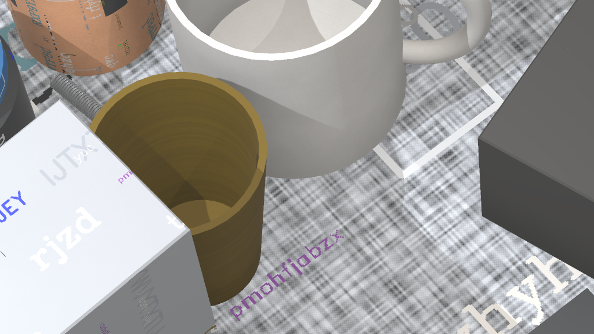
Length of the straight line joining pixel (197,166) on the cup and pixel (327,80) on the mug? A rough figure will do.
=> 3 inches
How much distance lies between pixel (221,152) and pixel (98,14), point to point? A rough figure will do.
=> 3 inches
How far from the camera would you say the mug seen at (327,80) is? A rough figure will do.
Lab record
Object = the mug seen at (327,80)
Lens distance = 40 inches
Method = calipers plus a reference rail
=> 40 inches
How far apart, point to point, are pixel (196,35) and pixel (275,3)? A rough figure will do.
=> 4 inches
